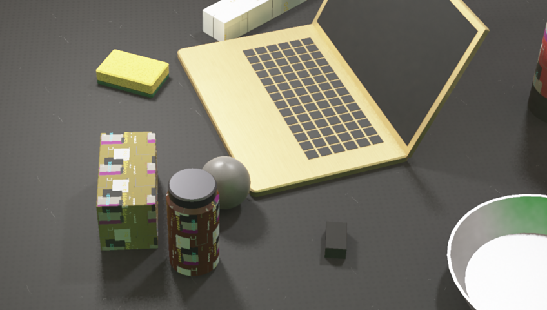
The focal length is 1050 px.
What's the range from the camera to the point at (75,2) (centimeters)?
168.8 cm

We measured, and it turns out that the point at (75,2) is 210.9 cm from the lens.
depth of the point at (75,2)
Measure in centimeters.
210.9 cm

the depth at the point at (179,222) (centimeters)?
148.4 cm

